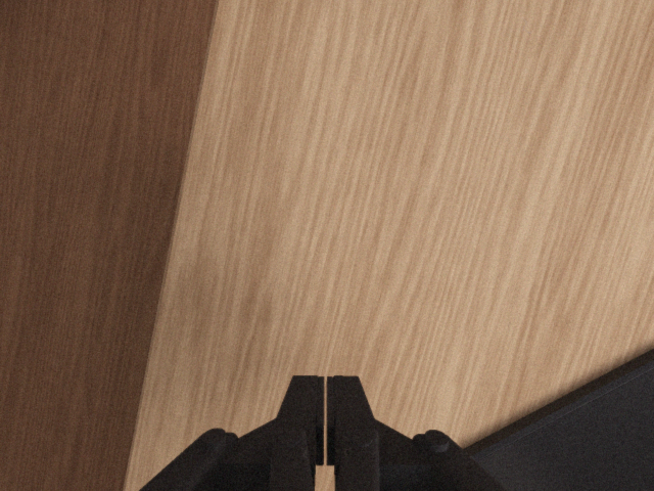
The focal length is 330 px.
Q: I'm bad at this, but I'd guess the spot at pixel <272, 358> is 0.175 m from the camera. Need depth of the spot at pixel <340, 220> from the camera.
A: Approximately 0.135 m.
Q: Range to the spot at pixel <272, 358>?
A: Approximately 0.141 m.
